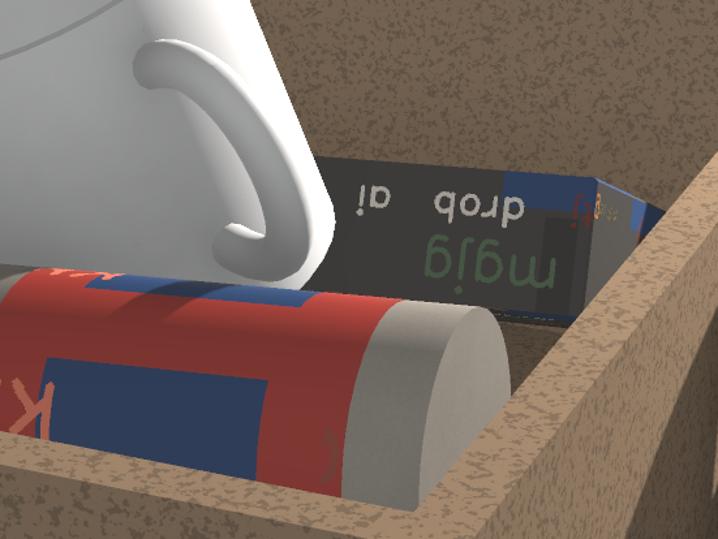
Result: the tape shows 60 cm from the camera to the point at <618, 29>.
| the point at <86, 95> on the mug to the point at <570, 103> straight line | 21.7 cm |
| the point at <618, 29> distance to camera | 60 cm |
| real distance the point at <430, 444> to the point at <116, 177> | 8.6 cm |
